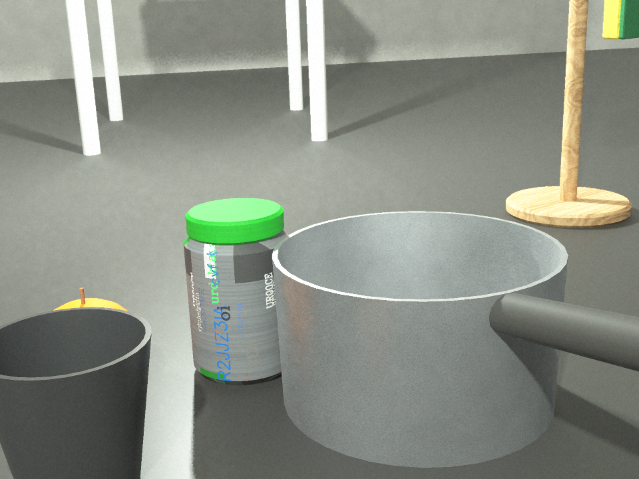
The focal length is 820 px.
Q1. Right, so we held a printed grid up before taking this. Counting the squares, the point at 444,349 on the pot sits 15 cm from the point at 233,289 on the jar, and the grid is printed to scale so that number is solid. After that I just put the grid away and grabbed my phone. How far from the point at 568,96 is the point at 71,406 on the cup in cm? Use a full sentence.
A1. From the point at 71,406 on the cup to the point at 568,96 it is 65.4 centimeters.

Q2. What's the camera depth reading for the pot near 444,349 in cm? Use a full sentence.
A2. Seen from the camera, the pot near 444,349 lies at a depth of 41.6 centimeters.

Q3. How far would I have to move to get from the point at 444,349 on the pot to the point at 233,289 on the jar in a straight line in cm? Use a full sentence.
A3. The 3D distance between the point at 444,349 on the pot and the point at 233,289 on the jar comes to 15 centimeters.

